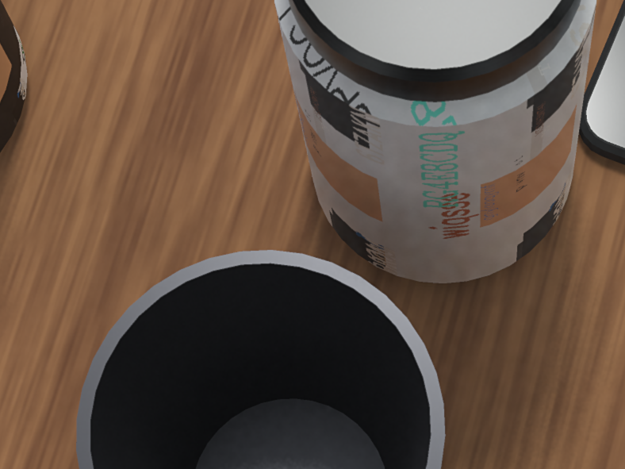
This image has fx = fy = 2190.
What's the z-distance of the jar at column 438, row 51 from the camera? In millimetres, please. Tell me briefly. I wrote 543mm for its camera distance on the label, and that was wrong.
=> Close to 425mm.
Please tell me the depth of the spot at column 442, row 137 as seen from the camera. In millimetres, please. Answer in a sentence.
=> It's about 449mm away.
